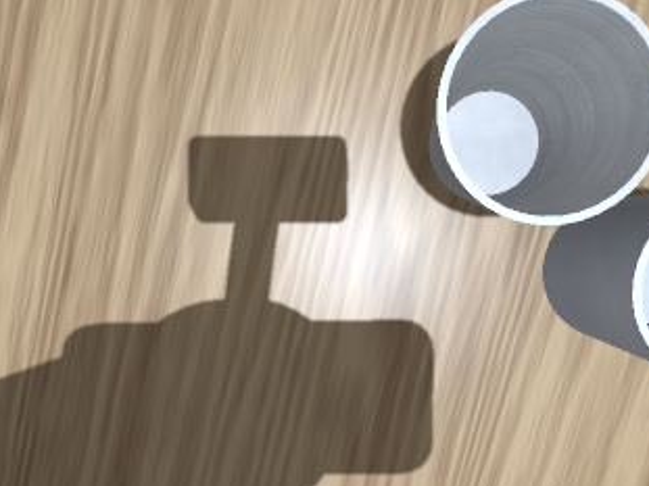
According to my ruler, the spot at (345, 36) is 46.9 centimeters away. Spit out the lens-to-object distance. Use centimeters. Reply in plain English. It's 46.9 centimeters.
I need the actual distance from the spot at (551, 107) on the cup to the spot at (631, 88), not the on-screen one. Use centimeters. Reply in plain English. It comes to 8.4 centimeters.
